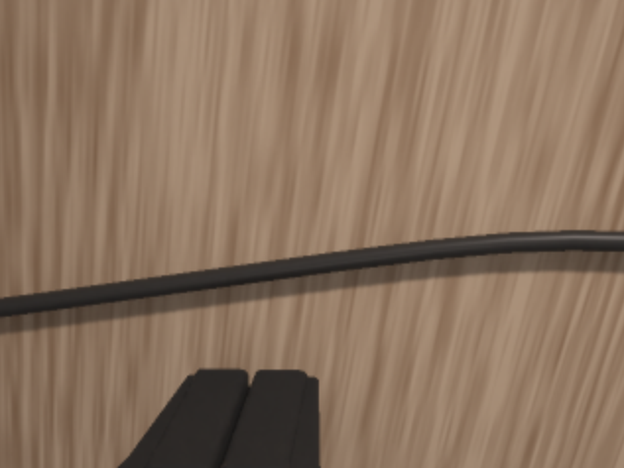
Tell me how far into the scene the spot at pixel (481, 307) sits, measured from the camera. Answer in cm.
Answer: 10.4
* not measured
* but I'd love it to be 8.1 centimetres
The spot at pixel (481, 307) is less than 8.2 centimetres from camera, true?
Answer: no
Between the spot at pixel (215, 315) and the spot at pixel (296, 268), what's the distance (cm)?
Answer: 1.8
